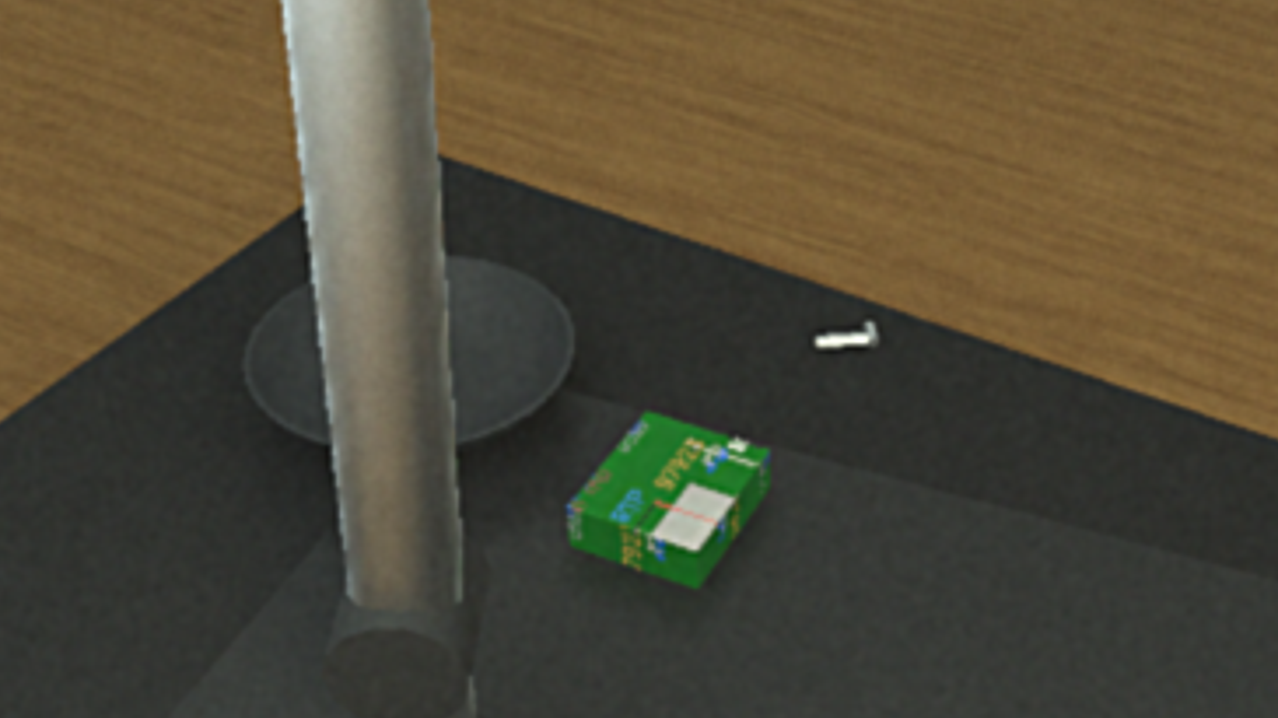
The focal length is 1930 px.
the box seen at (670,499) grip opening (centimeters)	7.7
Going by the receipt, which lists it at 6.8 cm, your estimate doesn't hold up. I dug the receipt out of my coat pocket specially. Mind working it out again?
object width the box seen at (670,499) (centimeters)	6.8
